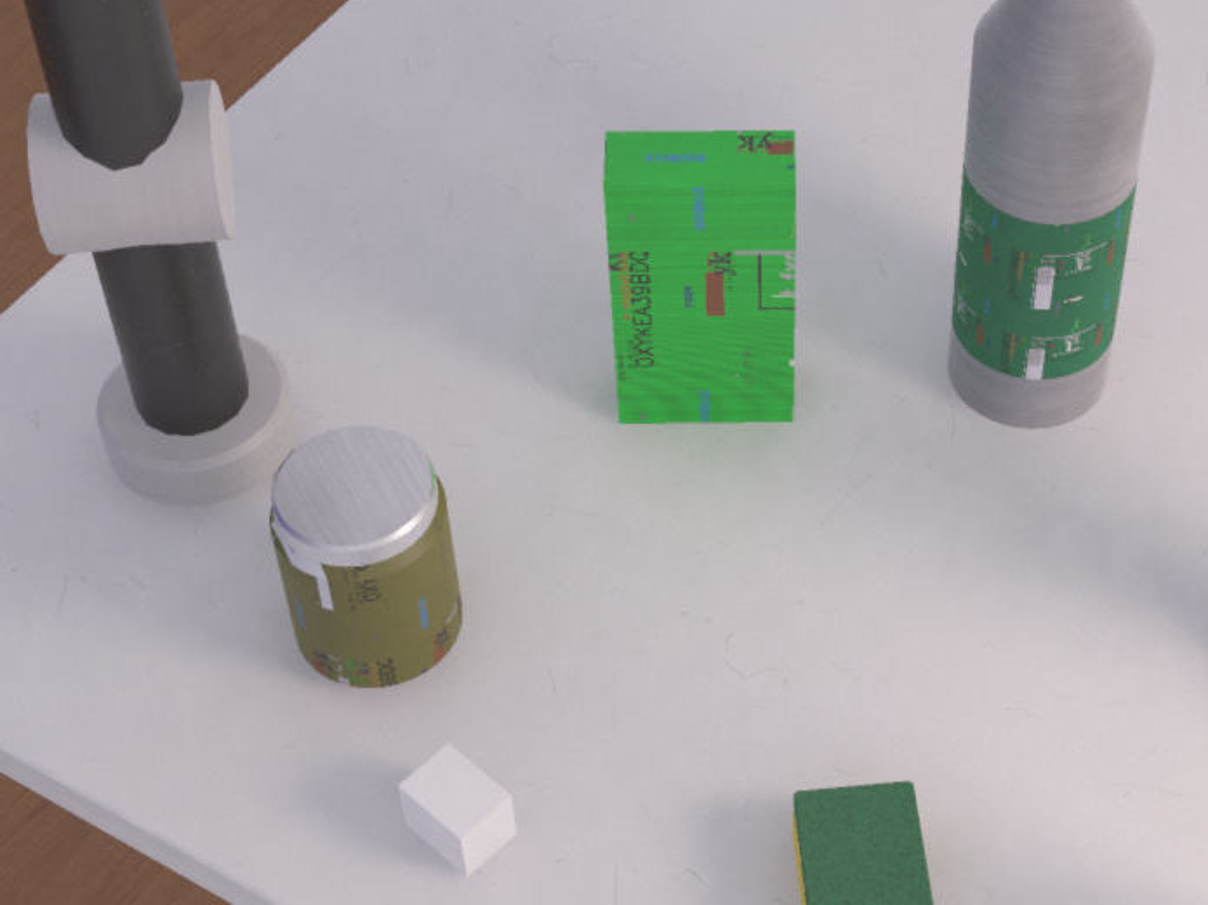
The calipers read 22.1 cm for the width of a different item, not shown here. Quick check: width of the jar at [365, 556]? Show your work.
Depth ~ 118.2 cm
Edge pixels: (281, 573), (451, 539)
Size in the image = sqrt((451 - 281)**2 + (573 - 539)**2) = 173 px
Focal length ~ 2520 px
Actual size = depth * size in the image / focal length = 118.2 * 173 / 2520 = 8.1 cm
